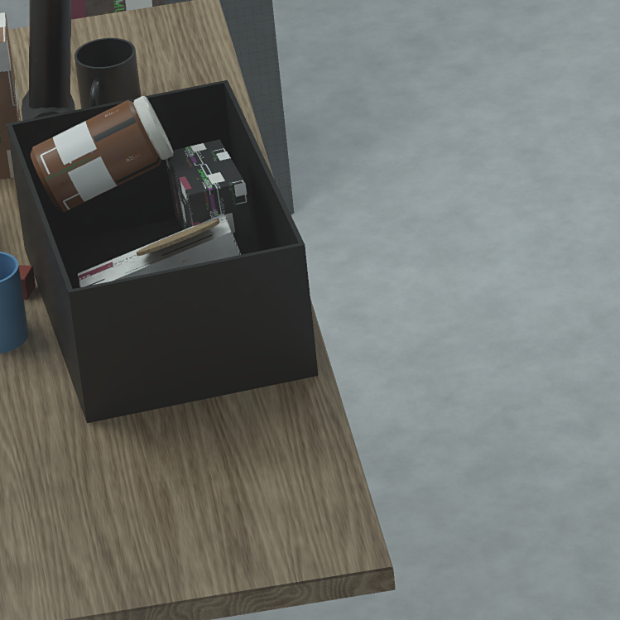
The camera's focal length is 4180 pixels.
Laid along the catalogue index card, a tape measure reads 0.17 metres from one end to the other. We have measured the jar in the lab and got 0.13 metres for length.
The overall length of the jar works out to 0.13 metres.
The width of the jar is 0.07 metres.
